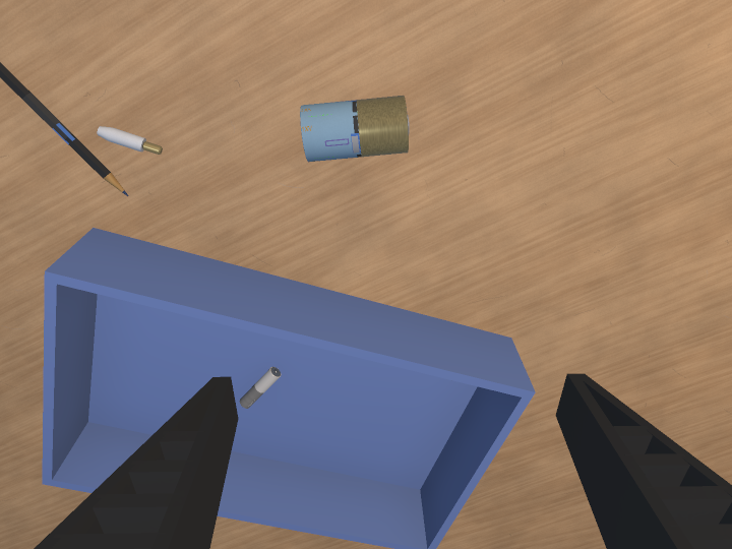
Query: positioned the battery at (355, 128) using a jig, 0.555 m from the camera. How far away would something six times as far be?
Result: 3.33 m
